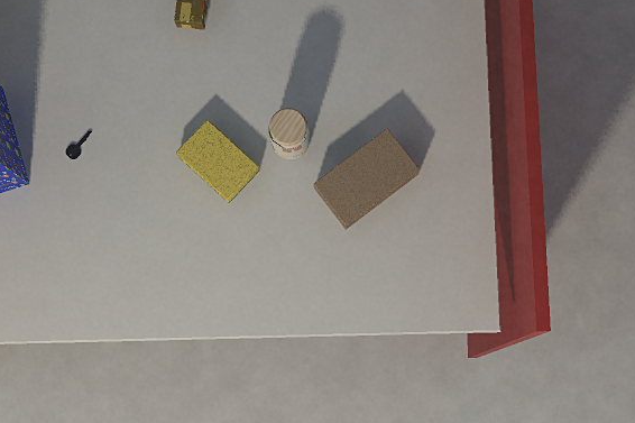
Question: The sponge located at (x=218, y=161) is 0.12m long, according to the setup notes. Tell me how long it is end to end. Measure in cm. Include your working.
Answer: True size = 12.0 cm (your figure)
There's nothing to calculate: the length is 12.0 cm.
